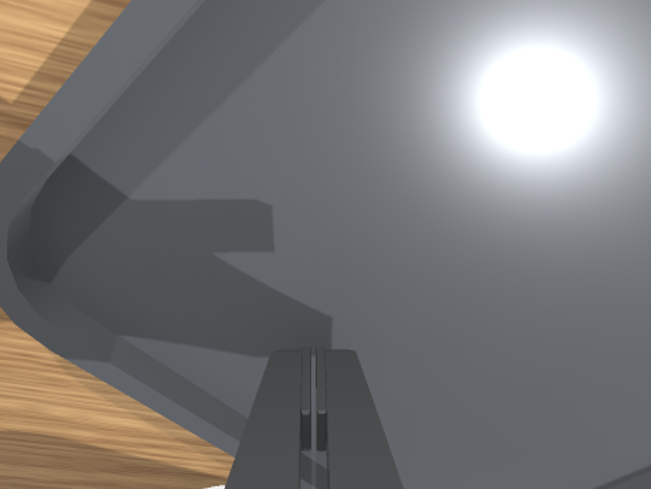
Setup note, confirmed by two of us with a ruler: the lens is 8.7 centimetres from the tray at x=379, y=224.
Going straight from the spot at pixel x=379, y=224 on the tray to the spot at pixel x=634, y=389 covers 8.6 centimetres.
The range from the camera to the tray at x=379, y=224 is 8.7 centimetres.
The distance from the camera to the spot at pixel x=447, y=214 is 8.6 centimetres.
